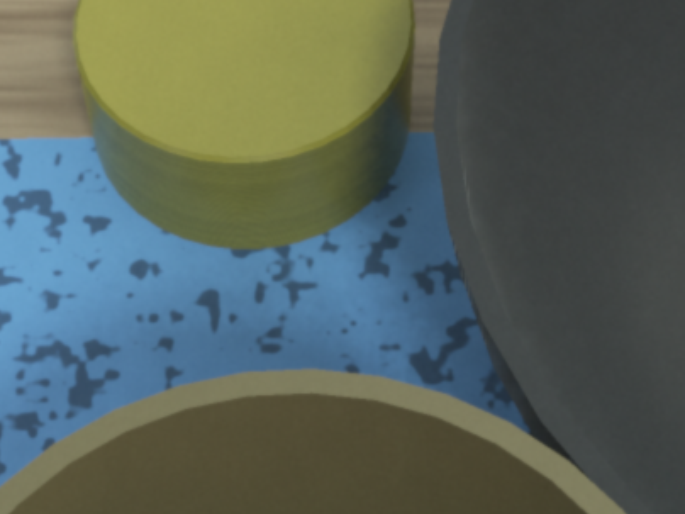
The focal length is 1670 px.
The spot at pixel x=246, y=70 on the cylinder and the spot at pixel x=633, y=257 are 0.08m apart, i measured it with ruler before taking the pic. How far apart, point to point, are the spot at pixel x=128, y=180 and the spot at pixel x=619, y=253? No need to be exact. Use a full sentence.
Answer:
As the crow flies, the spot at pixel x=128, y=180 to the spot at pixel x=619, y=253 is 0.1m.
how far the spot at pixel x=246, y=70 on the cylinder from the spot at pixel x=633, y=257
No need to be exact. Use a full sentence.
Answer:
Measured point to point, the spot at pixel x=246, y=70 on the cylinder and the spot at pixel x=633, y=257 are 0.08m apart.
